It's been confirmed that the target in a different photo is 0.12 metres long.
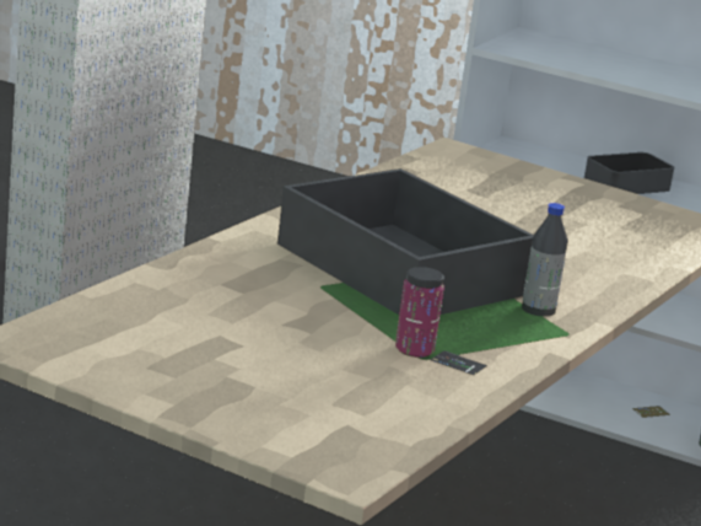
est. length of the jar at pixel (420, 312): 0.15 metres
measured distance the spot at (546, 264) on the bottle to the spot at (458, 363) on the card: 0.32 metres
